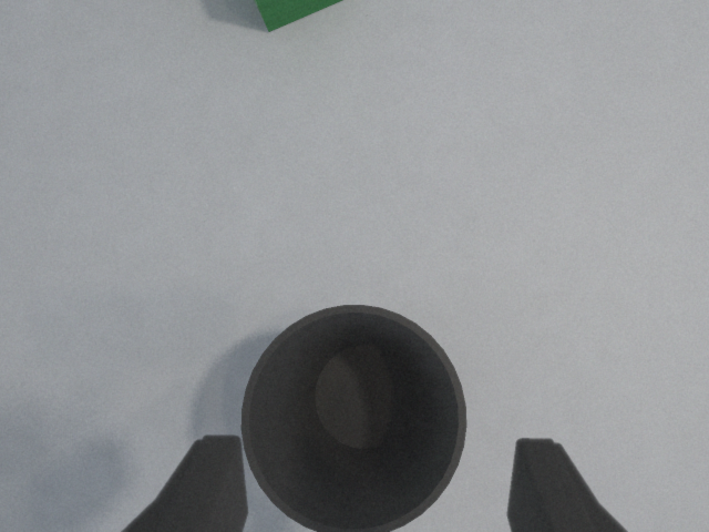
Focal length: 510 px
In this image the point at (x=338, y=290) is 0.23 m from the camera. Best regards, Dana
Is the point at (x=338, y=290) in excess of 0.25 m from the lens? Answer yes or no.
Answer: no
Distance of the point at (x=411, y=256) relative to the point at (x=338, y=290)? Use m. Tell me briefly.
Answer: 0.04 m
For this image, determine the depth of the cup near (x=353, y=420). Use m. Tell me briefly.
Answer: It's 0.22 m away.
